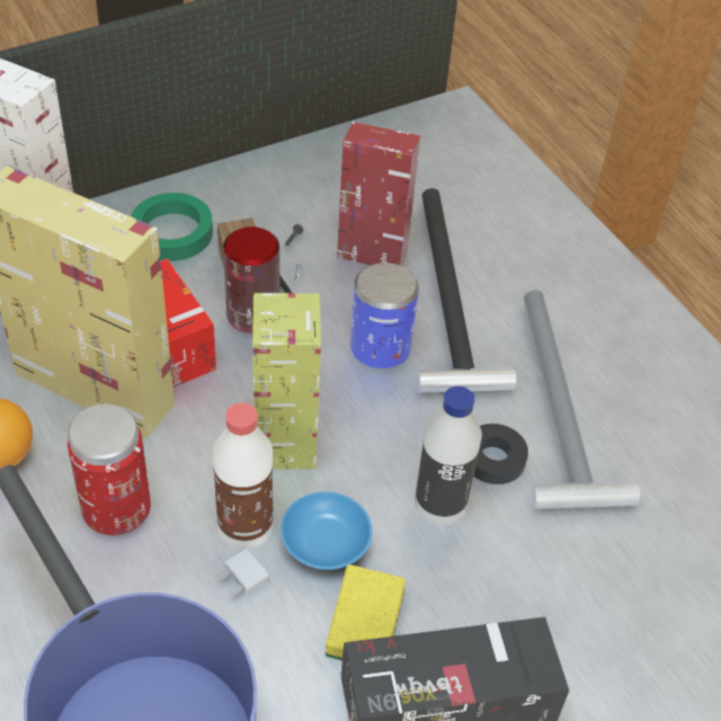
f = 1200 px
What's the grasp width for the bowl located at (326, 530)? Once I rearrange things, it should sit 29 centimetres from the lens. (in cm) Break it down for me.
Depth ≈ 125.4 cm
Edge pixels: (296, 500), (356, 560)
Size in the image = √((356 − 296)² + (560 − 500)²) = 85 px
Physical size = depth × size in the image ÷ focal length = 125.4 × 85 ÷ 1200 = 8.9 cm
